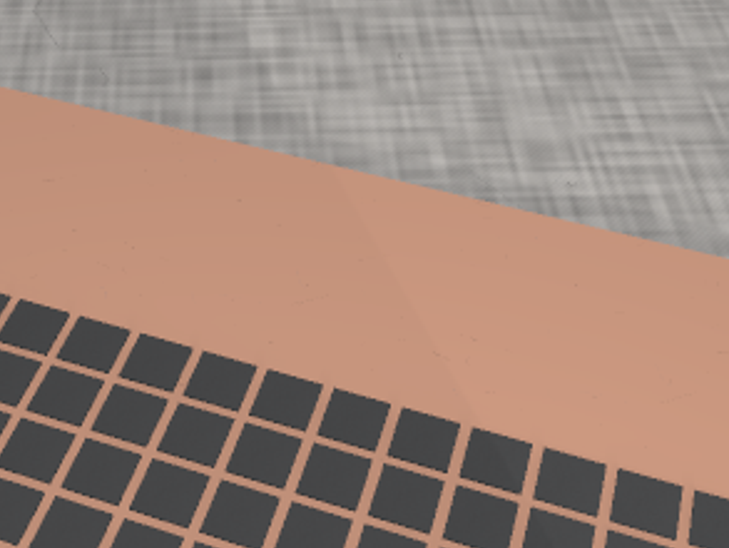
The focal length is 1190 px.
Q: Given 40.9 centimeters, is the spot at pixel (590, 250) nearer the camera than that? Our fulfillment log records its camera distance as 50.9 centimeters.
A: No.
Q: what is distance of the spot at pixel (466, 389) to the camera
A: 45.4 centimeters from the camera.
